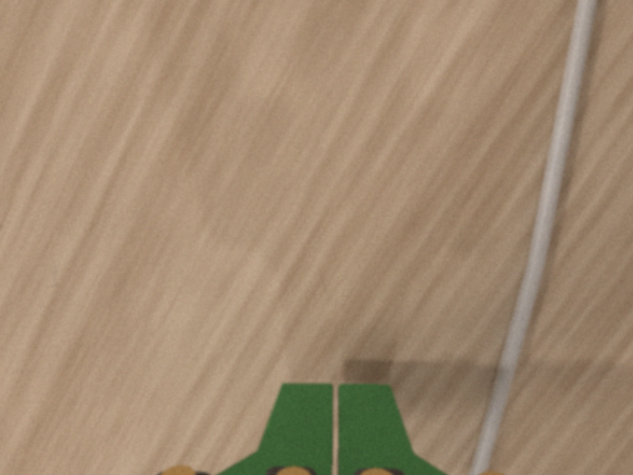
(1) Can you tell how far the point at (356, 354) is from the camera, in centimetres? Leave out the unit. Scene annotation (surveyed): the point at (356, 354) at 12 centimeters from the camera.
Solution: 12
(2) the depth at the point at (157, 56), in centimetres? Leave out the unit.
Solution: 11
